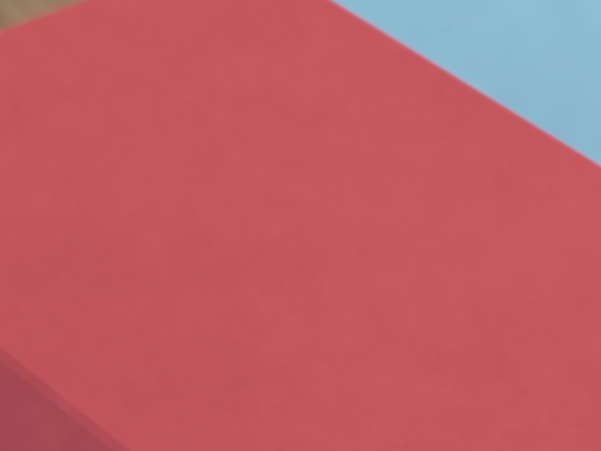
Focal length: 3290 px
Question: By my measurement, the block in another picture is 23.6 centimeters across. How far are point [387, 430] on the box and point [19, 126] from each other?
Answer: 7.5 centimeters

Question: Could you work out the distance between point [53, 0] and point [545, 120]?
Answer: It's about 229.8 centimeters.

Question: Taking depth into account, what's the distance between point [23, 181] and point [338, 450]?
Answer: Around 6.4 centimeters.

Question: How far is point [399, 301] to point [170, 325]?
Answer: Looks like 2.7 centimeters.

